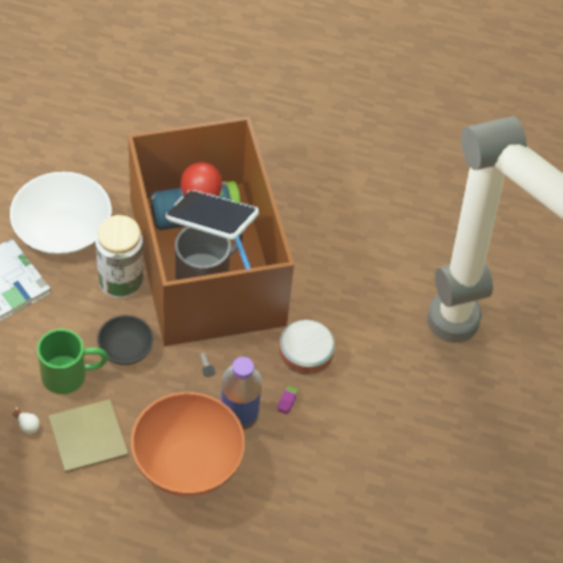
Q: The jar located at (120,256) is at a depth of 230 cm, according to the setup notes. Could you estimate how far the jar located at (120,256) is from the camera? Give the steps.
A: Depth = 230.0 cm (given)
No estimate is needed, so the answer is 230.0 cm.
